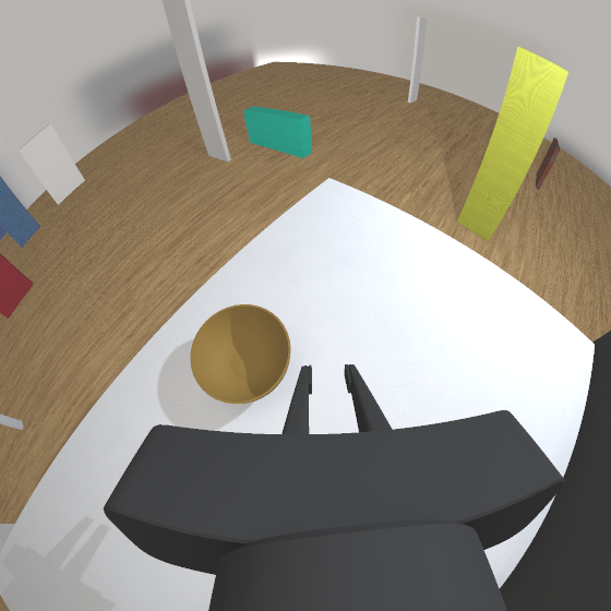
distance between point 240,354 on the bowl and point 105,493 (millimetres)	366
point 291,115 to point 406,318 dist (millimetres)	1748
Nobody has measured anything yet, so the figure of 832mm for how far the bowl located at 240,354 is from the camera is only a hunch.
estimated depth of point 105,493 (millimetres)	294
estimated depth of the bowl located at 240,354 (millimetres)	408
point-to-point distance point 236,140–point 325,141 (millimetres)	791
